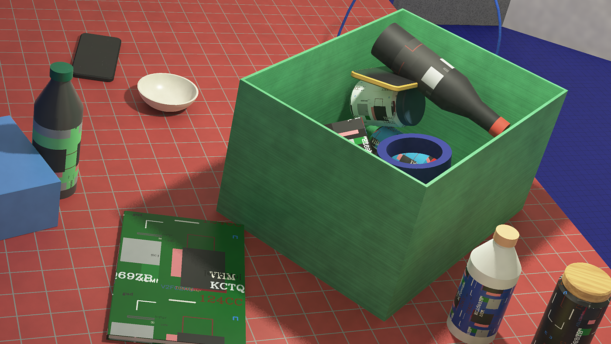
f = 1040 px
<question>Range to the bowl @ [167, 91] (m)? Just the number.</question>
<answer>1.73</answer>
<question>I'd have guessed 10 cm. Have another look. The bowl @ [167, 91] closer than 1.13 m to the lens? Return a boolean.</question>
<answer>false</answer>
